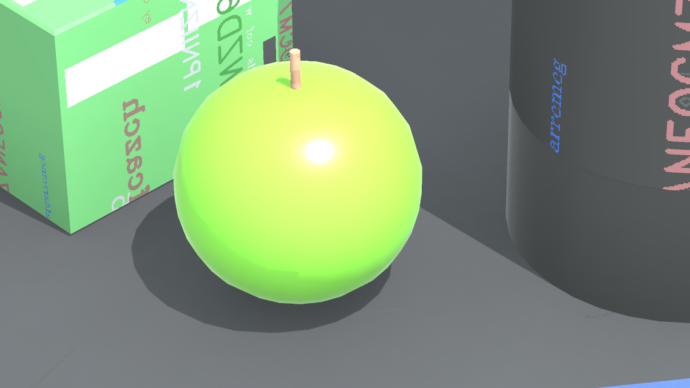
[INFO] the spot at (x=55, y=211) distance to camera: 72.2 centimetres
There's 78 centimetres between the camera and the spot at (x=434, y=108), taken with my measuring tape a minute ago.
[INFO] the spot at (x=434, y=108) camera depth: 78 centimetres
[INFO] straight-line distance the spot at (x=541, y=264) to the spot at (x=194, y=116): 9.7 centimetres
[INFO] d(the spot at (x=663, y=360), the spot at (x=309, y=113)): 10.6 centimetres
